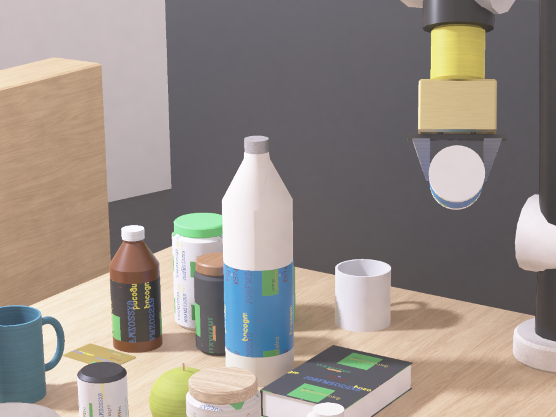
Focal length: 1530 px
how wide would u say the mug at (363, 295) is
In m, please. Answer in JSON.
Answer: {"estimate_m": 0.08}
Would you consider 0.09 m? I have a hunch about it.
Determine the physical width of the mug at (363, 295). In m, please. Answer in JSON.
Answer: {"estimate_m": 0.08}
